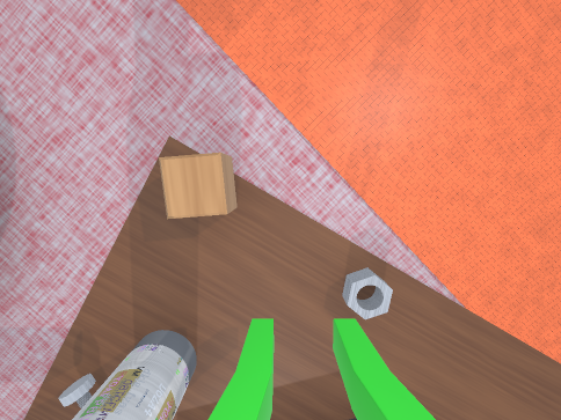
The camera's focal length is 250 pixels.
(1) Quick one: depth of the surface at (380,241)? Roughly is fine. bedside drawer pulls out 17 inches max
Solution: It's roughly 7 inches from the lens.
